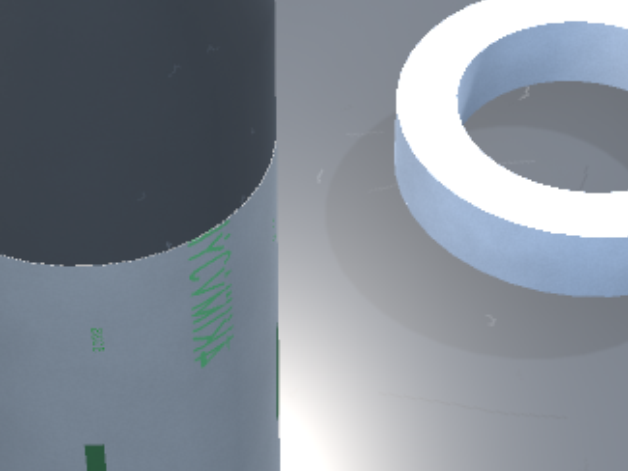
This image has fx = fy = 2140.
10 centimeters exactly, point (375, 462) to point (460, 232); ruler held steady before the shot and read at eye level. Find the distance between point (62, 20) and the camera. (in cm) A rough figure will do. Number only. 47
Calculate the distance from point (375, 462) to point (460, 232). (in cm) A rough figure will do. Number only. 10
